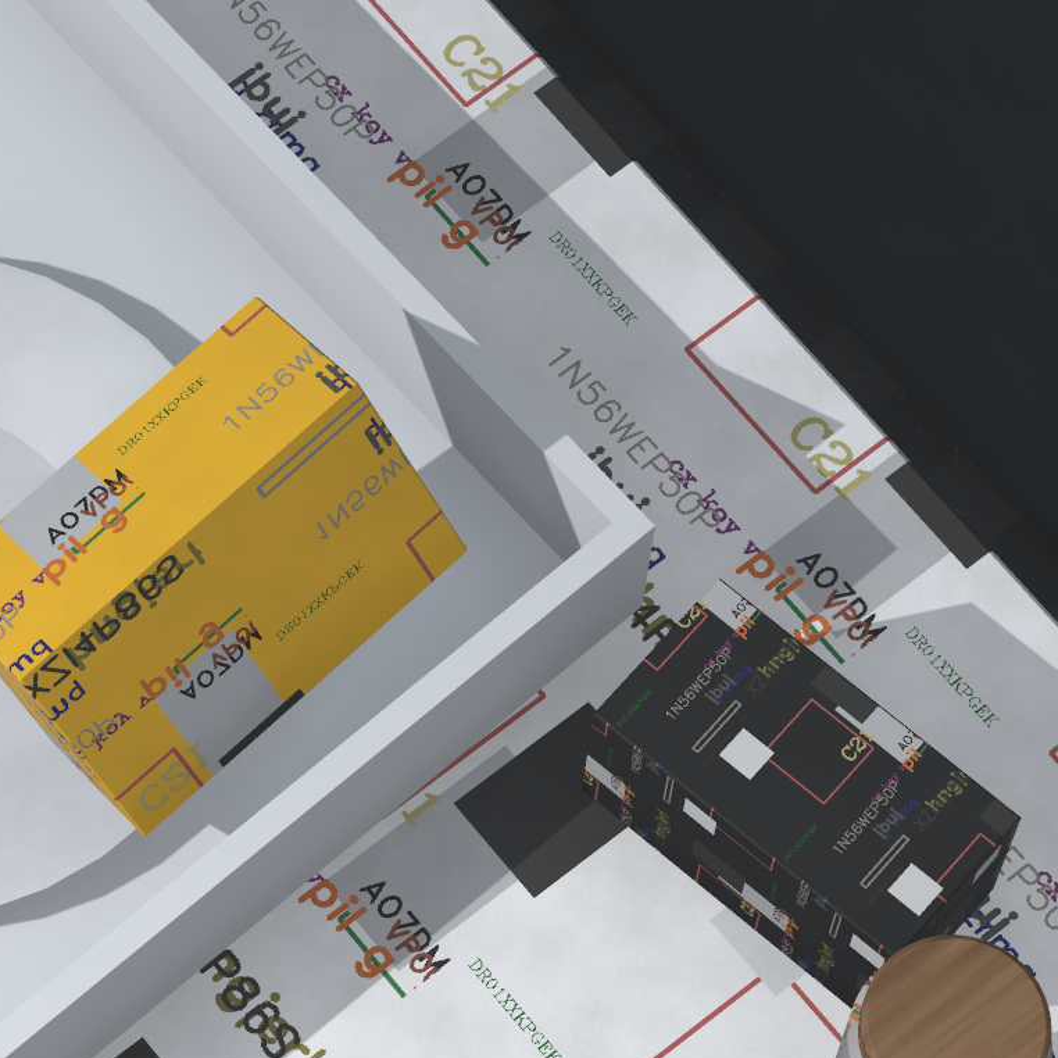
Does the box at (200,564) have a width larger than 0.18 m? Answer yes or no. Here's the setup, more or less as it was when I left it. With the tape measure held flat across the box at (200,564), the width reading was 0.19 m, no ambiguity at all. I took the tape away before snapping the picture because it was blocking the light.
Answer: Yes.
